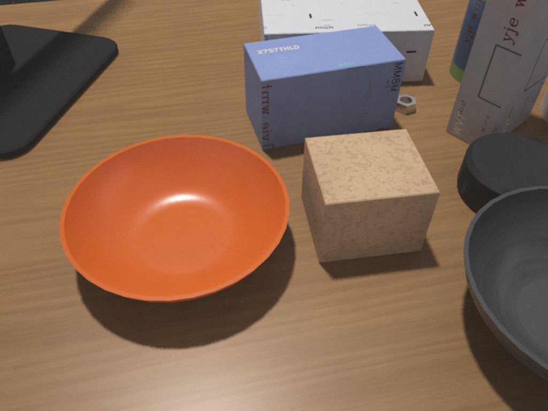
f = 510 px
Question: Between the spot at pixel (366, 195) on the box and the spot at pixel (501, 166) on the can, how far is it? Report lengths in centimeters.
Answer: ~13.9cm

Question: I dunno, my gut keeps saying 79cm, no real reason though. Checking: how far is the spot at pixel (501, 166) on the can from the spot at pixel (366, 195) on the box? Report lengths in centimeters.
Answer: ~13.9cm

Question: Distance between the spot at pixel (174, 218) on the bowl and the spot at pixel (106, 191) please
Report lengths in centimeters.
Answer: ~5.7cm

